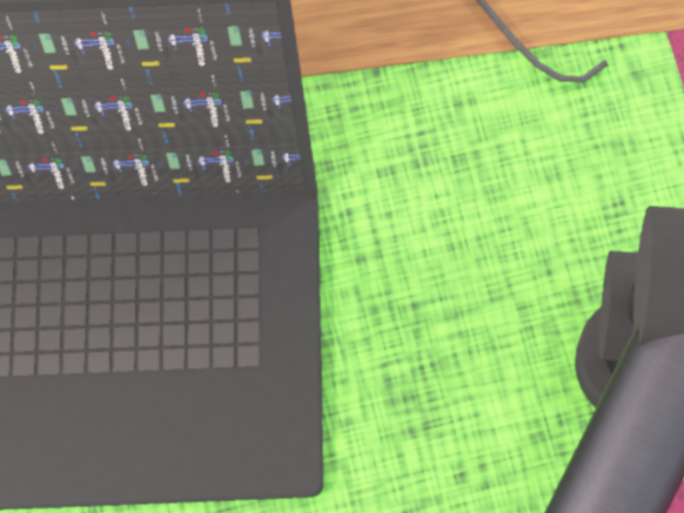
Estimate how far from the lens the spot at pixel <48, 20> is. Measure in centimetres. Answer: It's about 102cm away.
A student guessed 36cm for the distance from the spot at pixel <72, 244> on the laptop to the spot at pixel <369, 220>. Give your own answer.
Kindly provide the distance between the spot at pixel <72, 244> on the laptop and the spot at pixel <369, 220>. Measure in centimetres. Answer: Around 23.2cm, point to point.
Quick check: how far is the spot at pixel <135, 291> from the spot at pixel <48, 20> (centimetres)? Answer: About 23.4cm.
